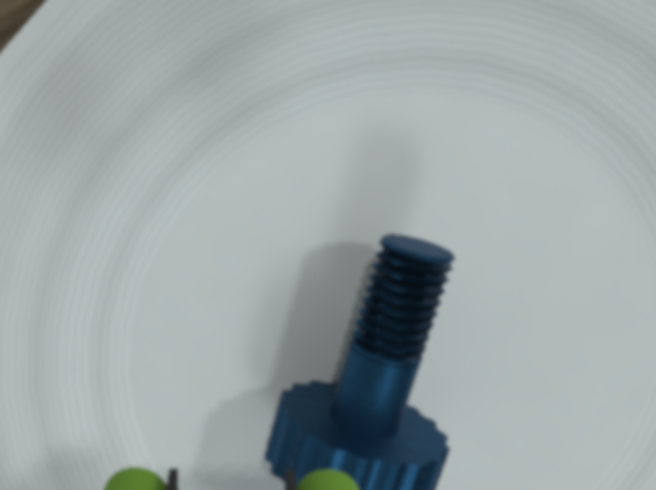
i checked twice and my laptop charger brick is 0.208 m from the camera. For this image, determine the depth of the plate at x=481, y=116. 0.194 m
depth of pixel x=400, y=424 0.187 m
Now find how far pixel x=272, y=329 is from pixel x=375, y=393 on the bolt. 0.033 m
